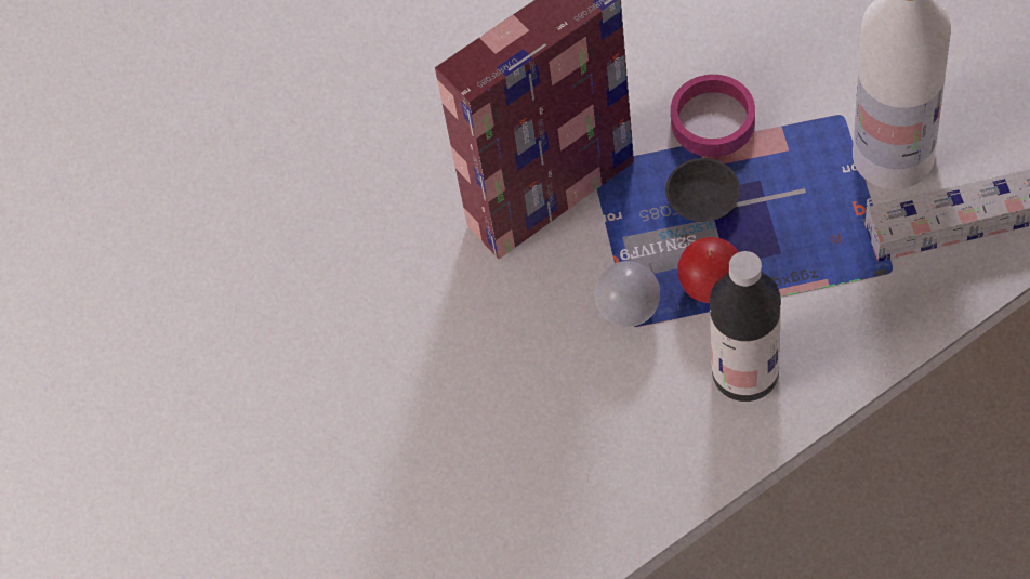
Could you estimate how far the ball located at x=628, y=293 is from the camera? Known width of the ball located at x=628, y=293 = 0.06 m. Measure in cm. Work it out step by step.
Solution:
Physical span ≈ 6.0 cm (from the question)
Endpoints: (595, 293), (659, 293)
Apparent span = 659 − 595 = 64 px
Focal length ≈ 2230 px
Depth = focal length × physical span ÷ apparent span = 2230 × 6.0 ÷ 64 = 209.1 cm
